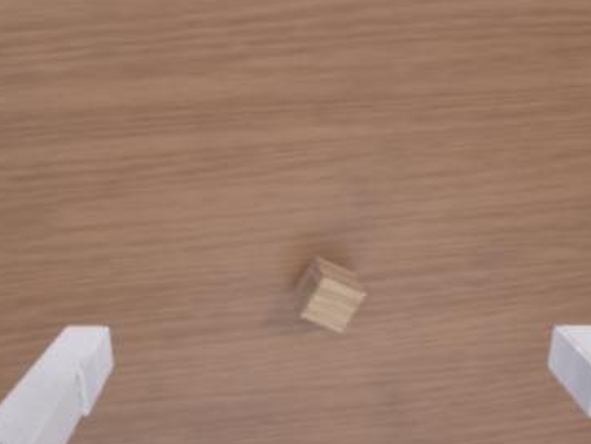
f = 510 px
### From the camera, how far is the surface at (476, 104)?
0.27 meters

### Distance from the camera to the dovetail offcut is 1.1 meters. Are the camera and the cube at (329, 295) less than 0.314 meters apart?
Yep

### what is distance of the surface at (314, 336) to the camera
0.309 meters

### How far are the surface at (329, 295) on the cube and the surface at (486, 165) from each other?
0.113 meters

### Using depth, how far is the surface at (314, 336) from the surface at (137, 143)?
0.152 meters

